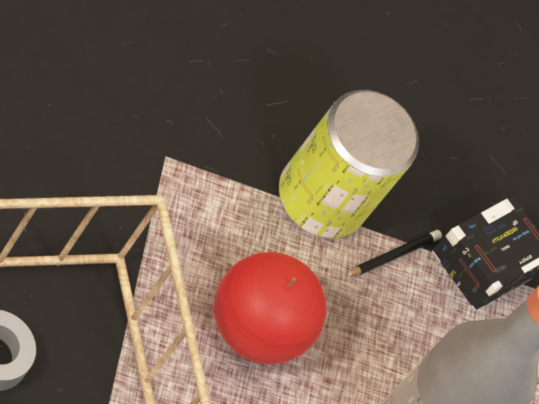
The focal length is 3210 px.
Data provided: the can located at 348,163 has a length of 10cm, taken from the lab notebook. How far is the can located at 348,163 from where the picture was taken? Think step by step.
True span: about 10.0 cm, as given
Endpoints: (301, 226), (396, 102)
Apparent span = sqrt((396 - 301)^2 + (226 - 102)^2) = 156 px
Distance from the camera = focal length * true span / apparent span = 3210 * 10.0 / 156 = 205.8 cm
